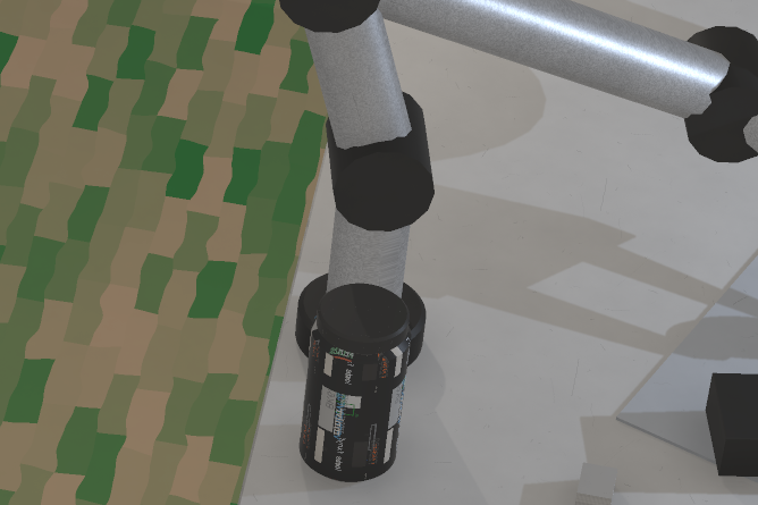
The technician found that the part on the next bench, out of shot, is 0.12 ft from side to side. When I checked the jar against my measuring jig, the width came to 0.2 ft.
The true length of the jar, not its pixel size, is 0.4 ft.
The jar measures 0.2 ft across.
